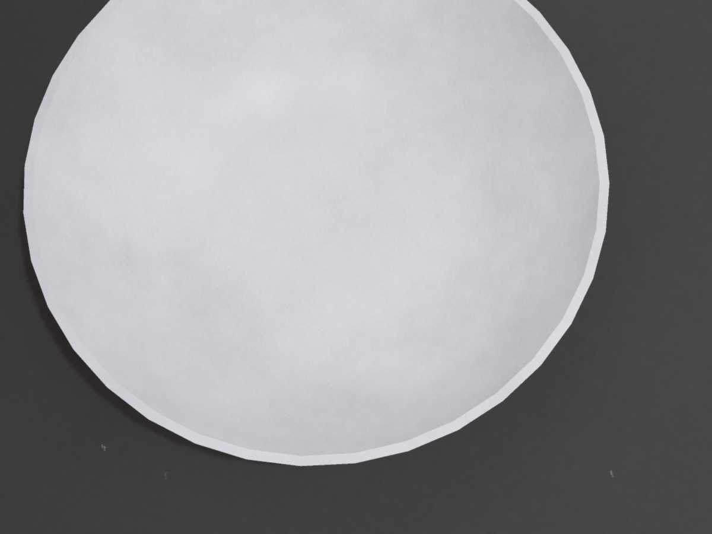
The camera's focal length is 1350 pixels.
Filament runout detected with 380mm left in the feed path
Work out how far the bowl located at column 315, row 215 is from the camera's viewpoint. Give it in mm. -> approx. 471mm
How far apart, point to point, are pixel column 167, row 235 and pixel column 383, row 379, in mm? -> approx. 91mm
